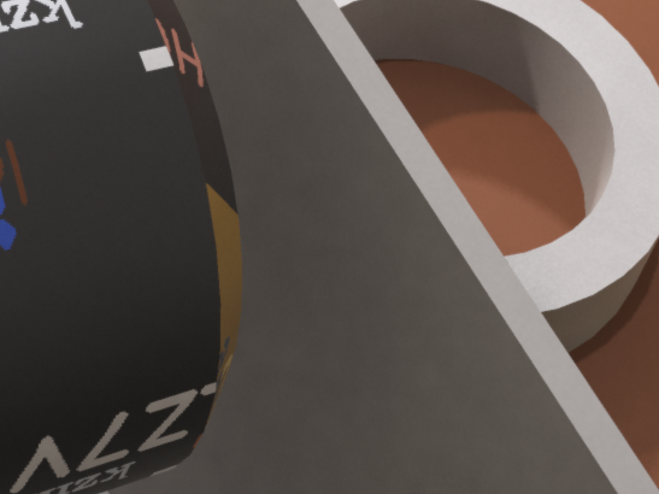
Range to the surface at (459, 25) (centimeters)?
46.1 centimeters
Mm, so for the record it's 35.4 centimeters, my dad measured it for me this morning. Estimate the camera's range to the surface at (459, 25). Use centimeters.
35.4 centimeters
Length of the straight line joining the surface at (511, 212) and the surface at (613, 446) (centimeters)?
18.4 centimeters
